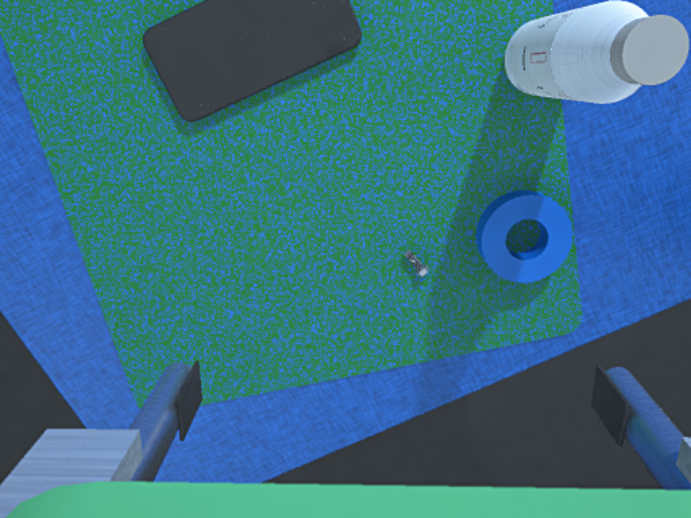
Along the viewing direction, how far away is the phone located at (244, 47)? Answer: ~16 inches
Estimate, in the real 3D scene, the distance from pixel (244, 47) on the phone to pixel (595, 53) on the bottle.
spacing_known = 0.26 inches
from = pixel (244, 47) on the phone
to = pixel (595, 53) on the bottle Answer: About 9 inches, going by the photo. Is 0.26 inches a typo?
